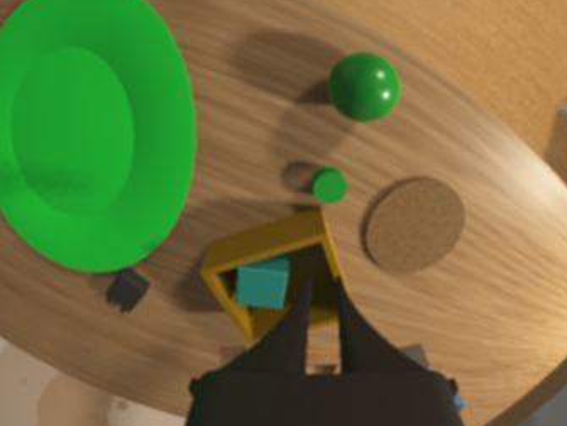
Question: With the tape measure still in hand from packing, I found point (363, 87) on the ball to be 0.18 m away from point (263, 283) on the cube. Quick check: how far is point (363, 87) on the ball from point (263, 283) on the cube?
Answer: 0.18 m

